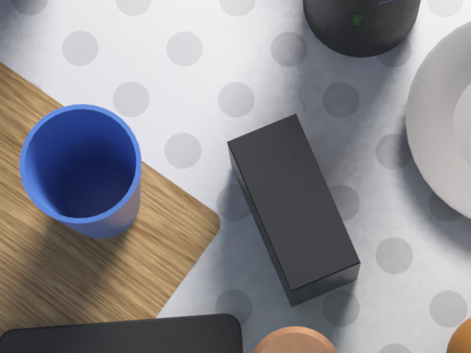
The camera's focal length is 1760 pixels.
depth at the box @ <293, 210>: 1057 millimeters
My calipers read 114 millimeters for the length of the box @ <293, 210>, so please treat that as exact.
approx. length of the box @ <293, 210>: 114 millimeters
